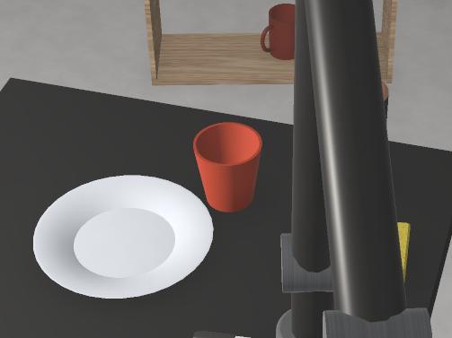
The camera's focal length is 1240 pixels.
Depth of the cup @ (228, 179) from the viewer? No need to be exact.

131 cm

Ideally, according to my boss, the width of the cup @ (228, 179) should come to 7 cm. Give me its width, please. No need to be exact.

6 cm

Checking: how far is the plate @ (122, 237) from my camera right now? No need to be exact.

131 cm

